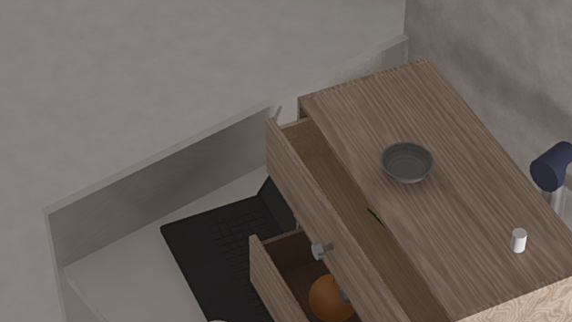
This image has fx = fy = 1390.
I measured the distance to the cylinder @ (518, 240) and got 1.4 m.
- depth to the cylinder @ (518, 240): 1.4 m
